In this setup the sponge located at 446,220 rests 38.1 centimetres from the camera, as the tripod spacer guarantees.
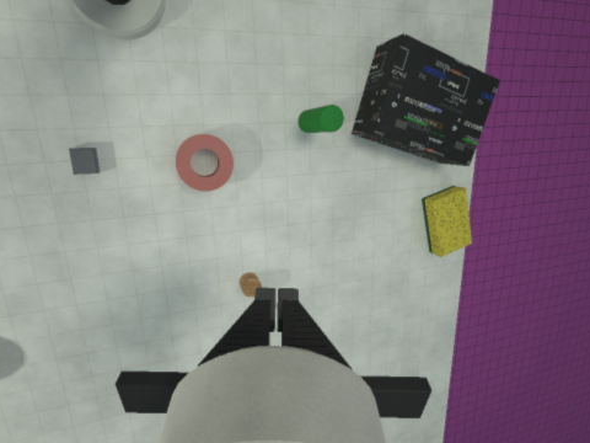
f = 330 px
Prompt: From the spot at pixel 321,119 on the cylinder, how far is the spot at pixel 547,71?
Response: ~120.5 centimetres

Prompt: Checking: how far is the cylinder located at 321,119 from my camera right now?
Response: ~26.6 centimetres

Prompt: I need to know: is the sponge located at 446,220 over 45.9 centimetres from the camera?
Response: No

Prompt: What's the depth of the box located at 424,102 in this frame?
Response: ~30.8 centimetres

